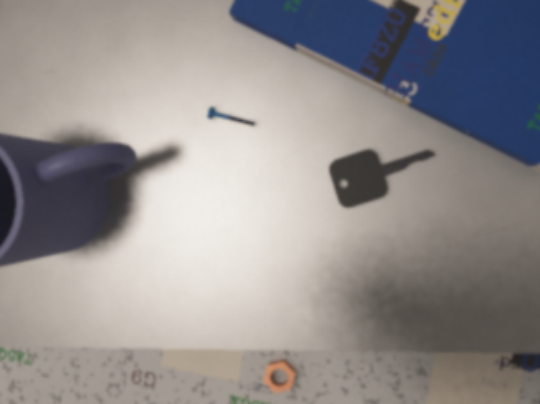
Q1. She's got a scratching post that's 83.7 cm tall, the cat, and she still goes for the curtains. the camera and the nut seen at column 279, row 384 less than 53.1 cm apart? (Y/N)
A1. Y

